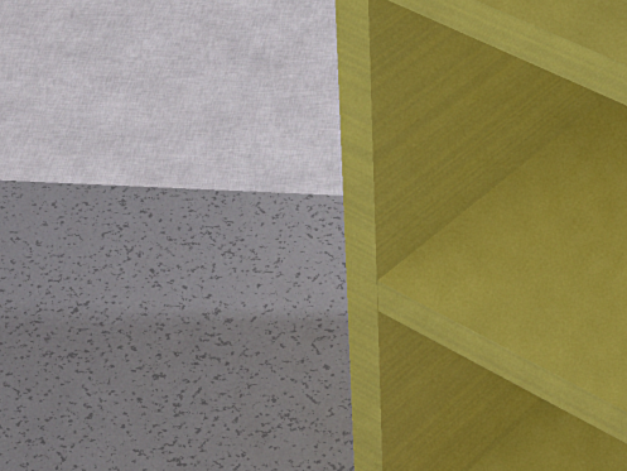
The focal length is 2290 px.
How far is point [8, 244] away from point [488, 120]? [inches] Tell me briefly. 13.1 in
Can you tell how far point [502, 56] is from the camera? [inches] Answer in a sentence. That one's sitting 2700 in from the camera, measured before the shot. That 2700 in doesn't fit this picture. I'd estimate 32.9 in.
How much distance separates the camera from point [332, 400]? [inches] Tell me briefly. 39.6 in from the camera.
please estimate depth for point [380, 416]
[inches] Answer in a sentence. I'd say 34.4 in.
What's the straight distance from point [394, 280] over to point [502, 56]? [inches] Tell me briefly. 3.6 in
